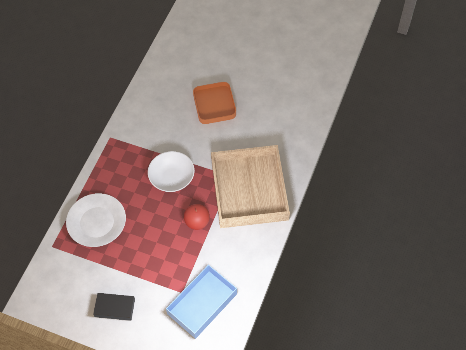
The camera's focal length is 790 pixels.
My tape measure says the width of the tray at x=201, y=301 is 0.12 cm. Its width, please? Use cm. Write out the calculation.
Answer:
0.12 cm can't be right, so I'll go by the picture.
Distance ≈ 225.8 cm
Edges: (186, 287), (217, 315)
Size in pixels = √((217 - 186)² + (315 - 287)²) = 42 px
Actual size = distance × size in pixels / focal length = 225.8 × 42 / 790 = 12.0 cm
